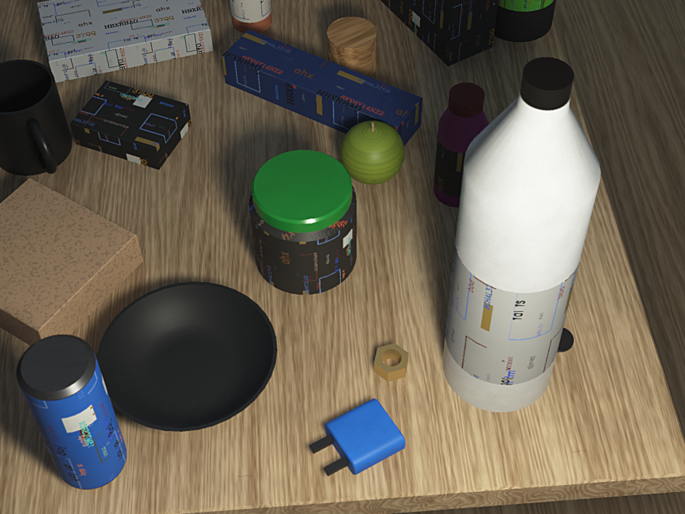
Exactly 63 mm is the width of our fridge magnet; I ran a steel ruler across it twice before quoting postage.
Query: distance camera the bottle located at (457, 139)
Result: ~924 mm
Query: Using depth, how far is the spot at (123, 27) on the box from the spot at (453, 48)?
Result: ~339 mm
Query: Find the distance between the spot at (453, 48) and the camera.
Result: ~1095 mm
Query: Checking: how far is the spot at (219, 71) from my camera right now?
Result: ~1111 mm
